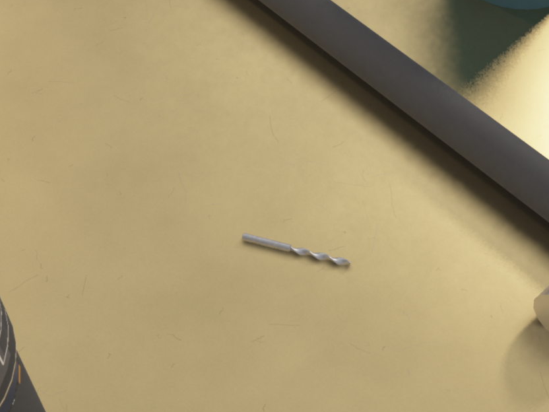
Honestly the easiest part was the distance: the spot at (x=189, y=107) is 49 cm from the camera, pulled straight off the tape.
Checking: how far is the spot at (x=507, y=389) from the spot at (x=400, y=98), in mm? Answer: 164
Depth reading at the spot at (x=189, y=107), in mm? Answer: 490
